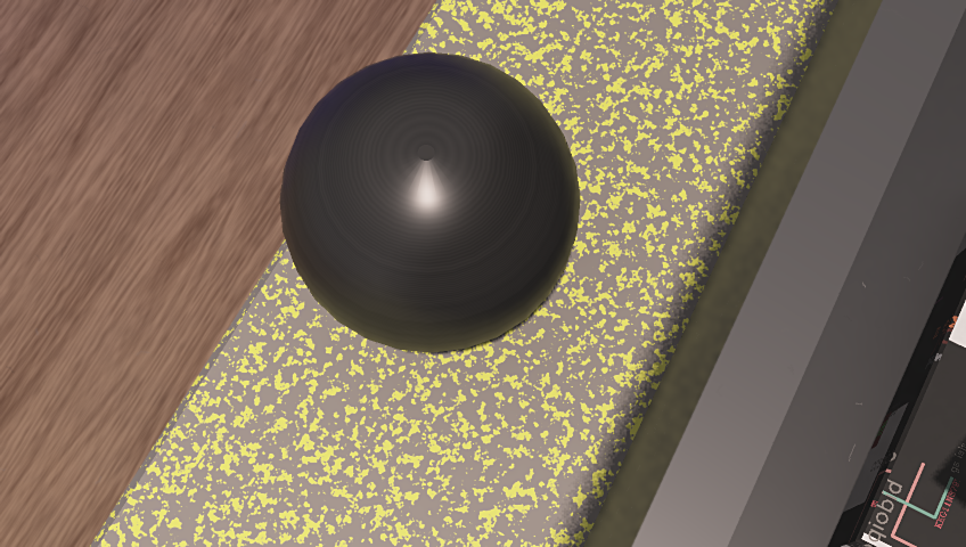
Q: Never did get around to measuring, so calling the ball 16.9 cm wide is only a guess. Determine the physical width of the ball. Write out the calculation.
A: Depth ~ 29.6 cm
Edges: (288, 155), (571, 249)
Size in the image = sqrt((571 - 288)**2 + (249 - 155)**2) = 298 px
Focal length ~ 1520 px
Actual size = depth * size in the image / focal length = 29.6 * 298 / 1520 = 5.8 cm
